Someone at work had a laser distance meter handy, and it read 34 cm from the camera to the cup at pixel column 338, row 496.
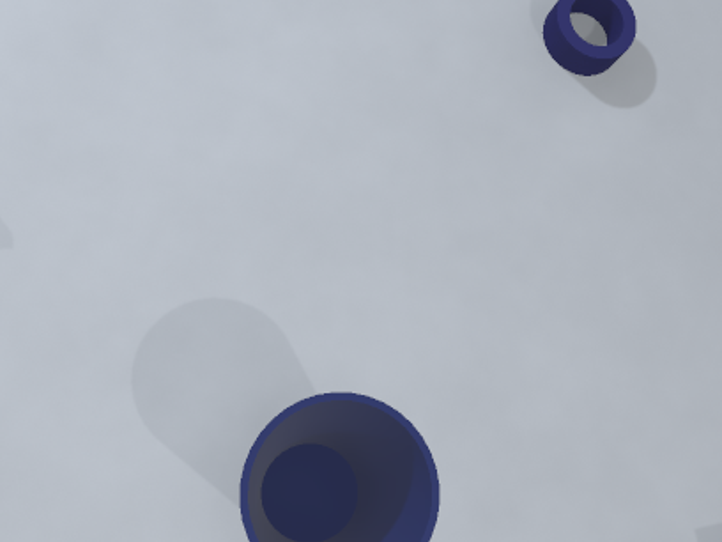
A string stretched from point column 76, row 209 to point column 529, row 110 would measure 22.3 cm.
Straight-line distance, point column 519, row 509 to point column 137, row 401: 17.5 cm.
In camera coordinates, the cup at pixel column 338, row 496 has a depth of 34 cm.
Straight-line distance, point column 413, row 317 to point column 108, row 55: 18.4 cm.
